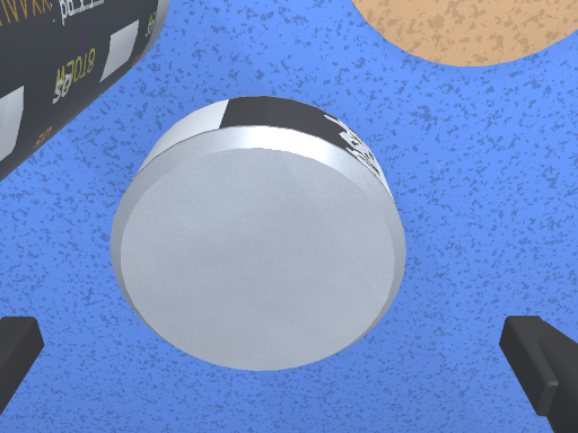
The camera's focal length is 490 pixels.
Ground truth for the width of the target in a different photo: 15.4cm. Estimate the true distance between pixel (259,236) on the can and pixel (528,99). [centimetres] approximately 9.3cm
